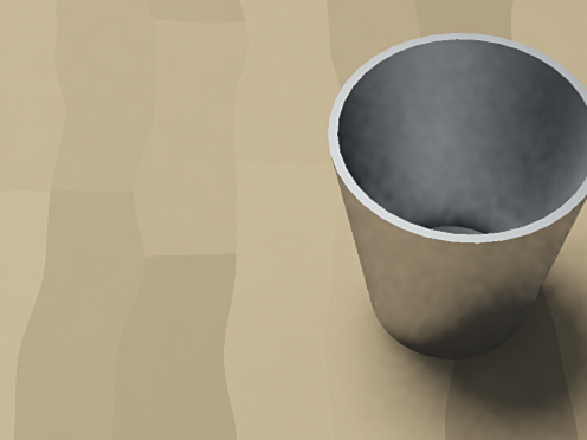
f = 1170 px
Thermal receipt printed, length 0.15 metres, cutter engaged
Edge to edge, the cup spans 0.085 metres.
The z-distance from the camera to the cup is 0.445 metres.
